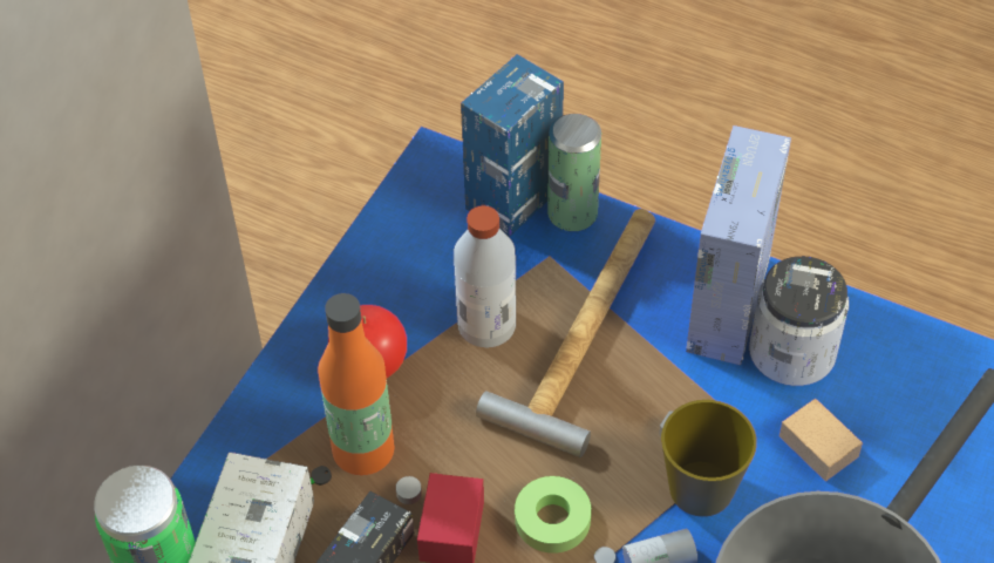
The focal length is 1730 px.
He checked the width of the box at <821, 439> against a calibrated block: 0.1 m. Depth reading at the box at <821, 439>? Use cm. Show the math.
Real span = 10.0 cm (given)
Endpoints: (794, 414), (847, 465)
Span in pixels = sqrt((847 - 794)^2 + (465 - 414)^2) = 74 px
Depth = focal length * real span / span in pixels = 1730 * 10.0 / 74 = 233.8 cm
